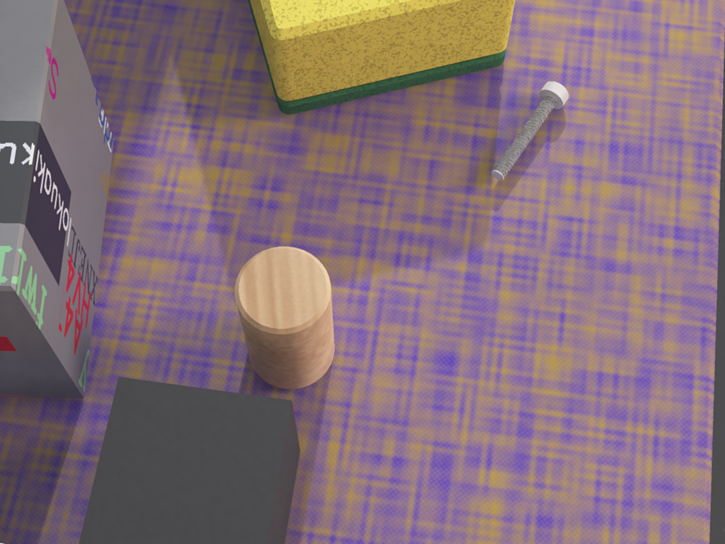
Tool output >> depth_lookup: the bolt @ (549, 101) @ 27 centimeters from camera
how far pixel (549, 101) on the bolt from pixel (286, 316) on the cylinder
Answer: Approximately 8.7 centimeters.
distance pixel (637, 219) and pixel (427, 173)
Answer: Approximately 4.6 centimeters.
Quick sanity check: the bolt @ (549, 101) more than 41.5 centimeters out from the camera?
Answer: No.
